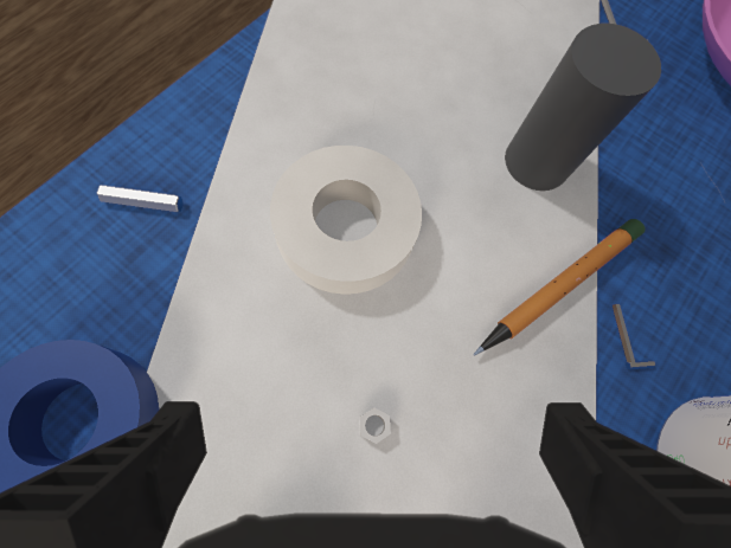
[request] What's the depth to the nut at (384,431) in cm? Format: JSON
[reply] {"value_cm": 17.6}
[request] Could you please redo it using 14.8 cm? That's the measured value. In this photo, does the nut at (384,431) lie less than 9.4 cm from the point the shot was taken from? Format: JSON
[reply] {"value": false}
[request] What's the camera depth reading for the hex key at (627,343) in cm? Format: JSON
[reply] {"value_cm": 17}
